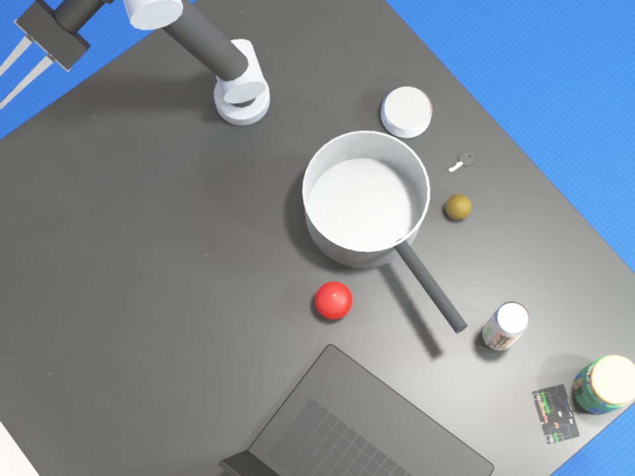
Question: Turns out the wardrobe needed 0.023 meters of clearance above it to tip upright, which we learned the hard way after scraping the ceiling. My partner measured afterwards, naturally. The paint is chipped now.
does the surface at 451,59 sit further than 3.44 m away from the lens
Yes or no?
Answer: No.

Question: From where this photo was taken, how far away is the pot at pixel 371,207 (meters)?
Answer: Approximately 1.8 m.

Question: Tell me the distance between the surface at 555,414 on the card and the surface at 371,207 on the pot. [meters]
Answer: Approximately 0.45 m.

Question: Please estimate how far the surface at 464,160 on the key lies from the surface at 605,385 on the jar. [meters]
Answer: Approximately 0.45 m.

